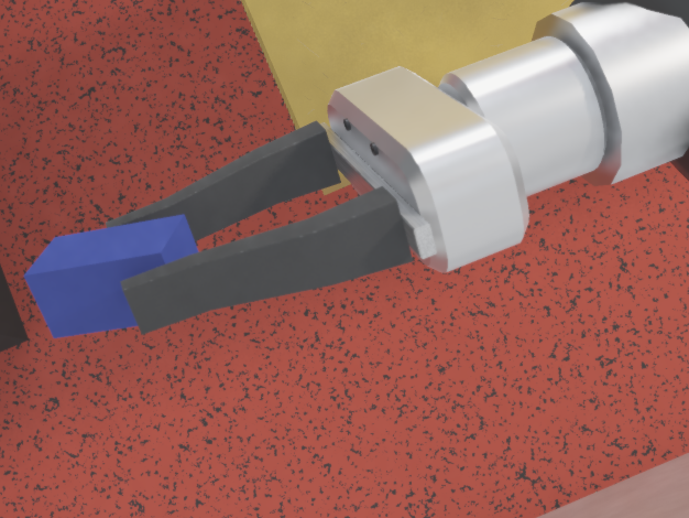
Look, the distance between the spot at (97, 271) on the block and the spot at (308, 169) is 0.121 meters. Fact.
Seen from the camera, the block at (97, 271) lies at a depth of 0.424 meters.
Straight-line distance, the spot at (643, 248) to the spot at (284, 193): 1.104 meters.
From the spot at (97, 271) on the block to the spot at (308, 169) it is 0.121 meters.
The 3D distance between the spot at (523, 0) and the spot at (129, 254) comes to 0.337 meters.
